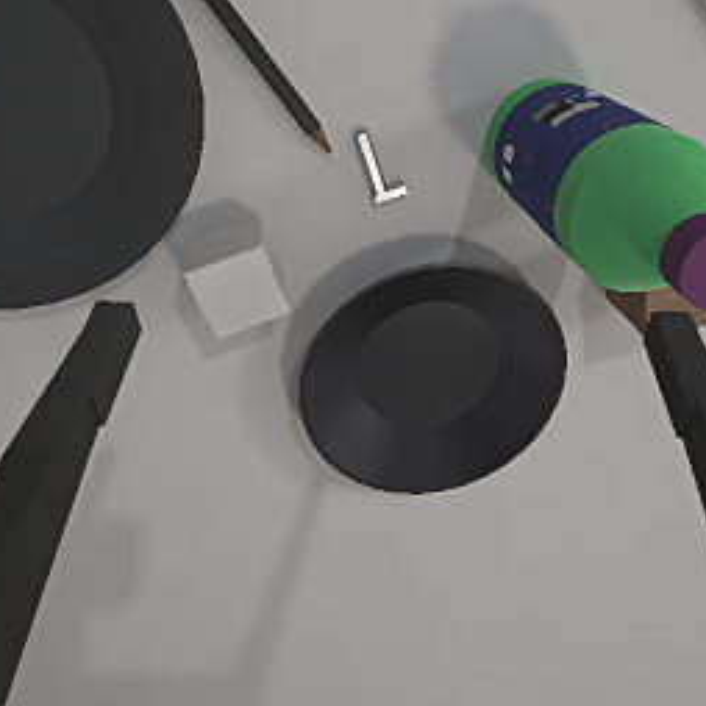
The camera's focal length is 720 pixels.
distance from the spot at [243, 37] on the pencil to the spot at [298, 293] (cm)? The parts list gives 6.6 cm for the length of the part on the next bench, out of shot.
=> 13.6 cm
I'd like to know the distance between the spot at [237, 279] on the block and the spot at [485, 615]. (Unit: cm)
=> 33.3 cm
